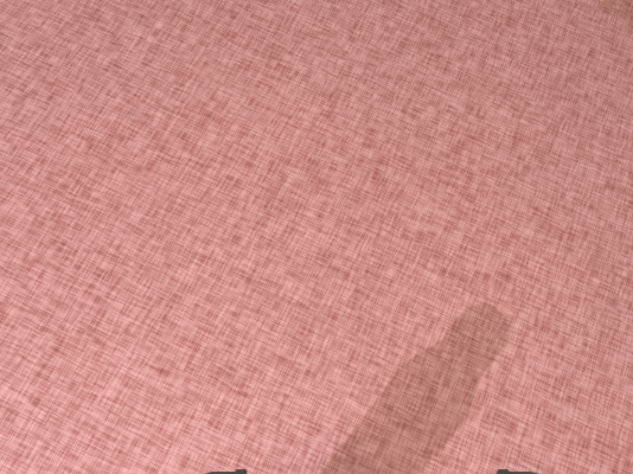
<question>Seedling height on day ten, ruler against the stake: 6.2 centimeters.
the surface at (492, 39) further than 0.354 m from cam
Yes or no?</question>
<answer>yes</answer>
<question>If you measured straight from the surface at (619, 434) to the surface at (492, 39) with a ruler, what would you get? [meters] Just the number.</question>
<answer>0.324</answer>
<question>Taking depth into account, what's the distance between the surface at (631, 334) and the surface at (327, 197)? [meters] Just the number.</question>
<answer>0.241</answer>
